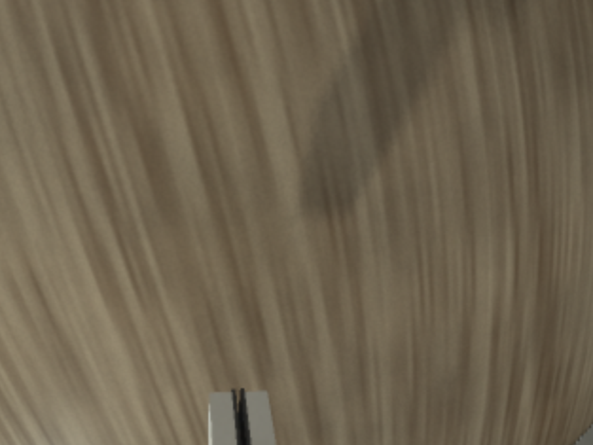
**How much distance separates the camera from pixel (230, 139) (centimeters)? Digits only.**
10.9

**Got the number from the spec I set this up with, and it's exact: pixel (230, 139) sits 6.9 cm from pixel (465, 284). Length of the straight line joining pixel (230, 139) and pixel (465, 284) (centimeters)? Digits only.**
6.9

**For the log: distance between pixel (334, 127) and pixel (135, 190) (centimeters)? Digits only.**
4.4

